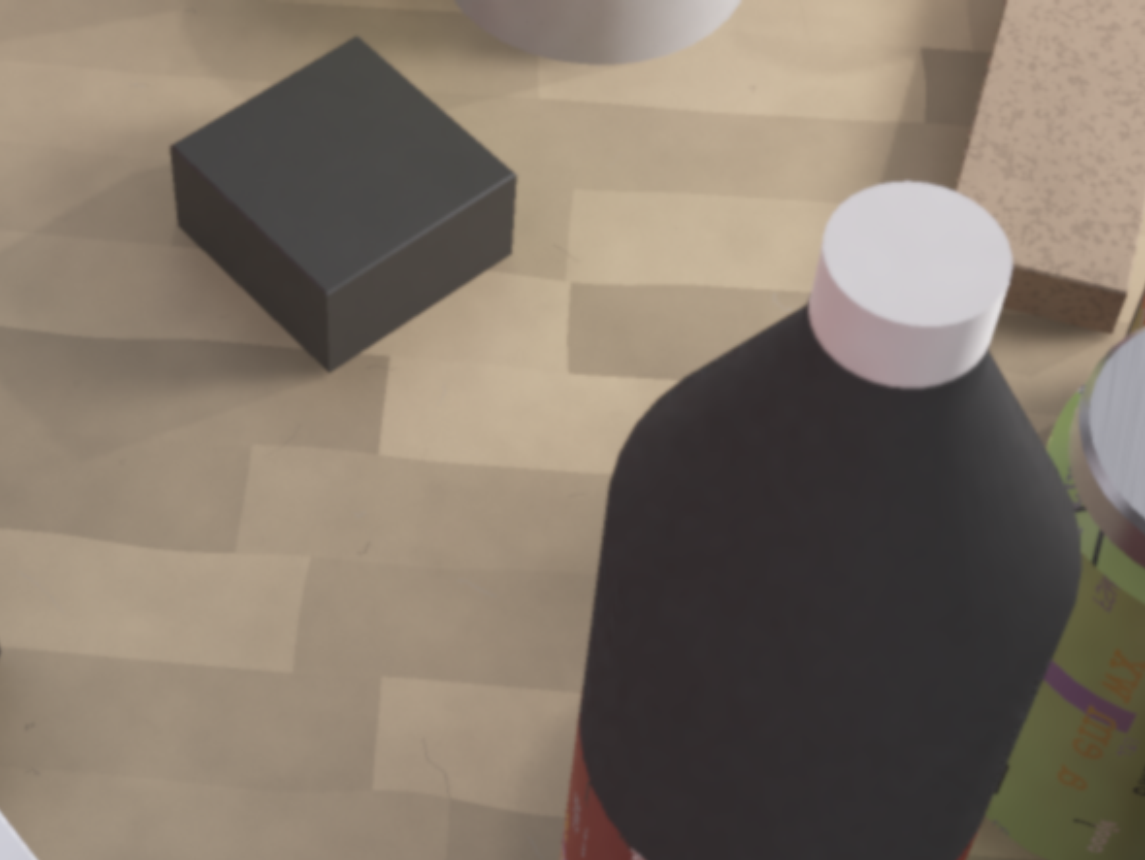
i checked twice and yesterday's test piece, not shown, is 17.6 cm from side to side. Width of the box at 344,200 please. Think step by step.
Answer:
Depth ≈ 77.8 cm
Endpoints: (227, 274), (456, 124)
Apparent span = √((456 - 227)² + (274 - 124)²) = 274 px
Focal length ≈ 2460 px
True span = depth · apparent span / focal length = 77.8 · 274 / 2460 = 8.7 cm
